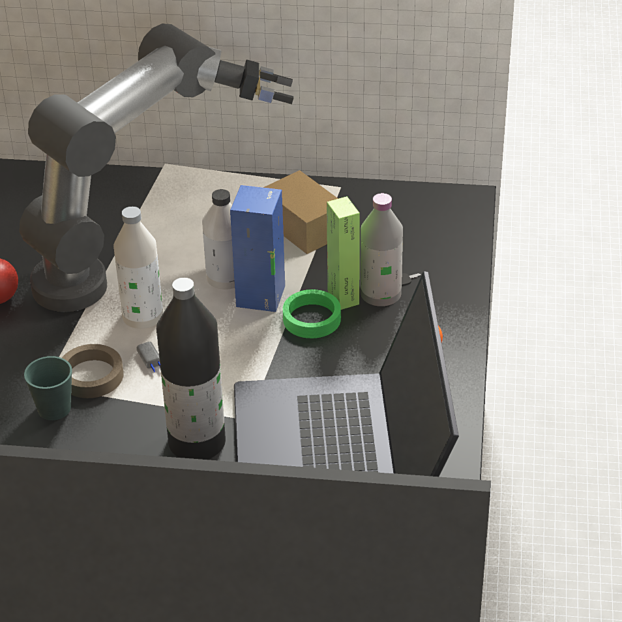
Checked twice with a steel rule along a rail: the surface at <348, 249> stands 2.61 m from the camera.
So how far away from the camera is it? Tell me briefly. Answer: Depth: 2.61 m.
